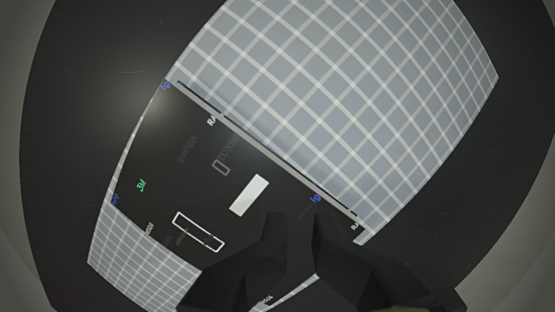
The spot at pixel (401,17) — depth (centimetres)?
around 13cm
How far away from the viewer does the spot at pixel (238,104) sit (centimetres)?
around 16cm
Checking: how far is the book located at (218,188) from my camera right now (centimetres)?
around 15cm
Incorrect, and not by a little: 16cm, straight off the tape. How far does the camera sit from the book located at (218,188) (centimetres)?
16cm
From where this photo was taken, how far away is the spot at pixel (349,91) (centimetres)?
around 16cm
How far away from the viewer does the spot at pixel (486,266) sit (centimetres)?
around 124cm
